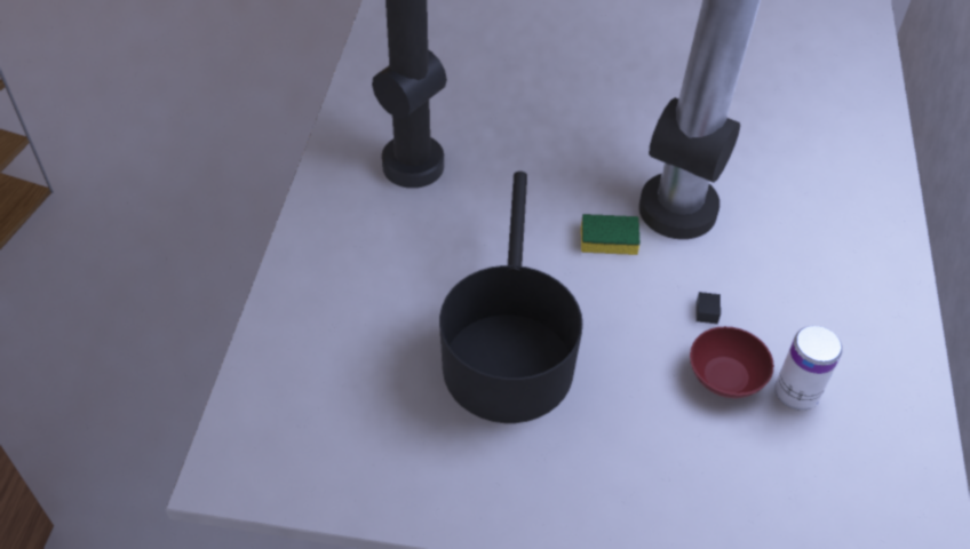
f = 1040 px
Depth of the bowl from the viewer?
Approx. 1.55 m.
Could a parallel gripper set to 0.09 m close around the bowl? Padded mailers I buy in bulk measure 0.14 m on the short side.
No.
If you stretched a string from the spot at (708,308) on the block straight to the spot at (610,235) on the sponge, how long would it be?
Approx. 0.2 m.
